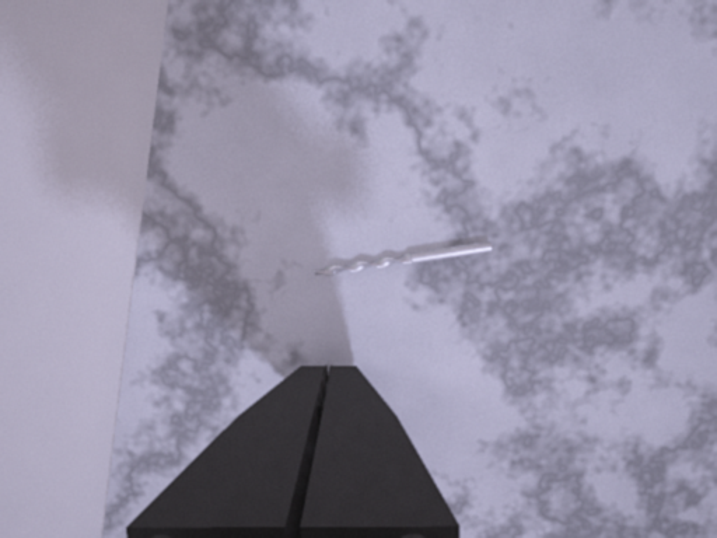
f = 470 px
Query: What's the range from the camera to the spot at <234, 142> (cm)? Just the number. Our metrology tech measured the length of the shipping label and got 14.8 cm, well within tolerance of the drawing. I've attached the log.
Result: 13.8
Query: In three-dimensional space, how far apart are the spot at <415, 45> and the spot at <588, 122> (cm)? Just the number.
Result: 5.4
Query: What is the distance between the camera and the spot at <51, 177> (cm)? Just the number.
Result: 14.4
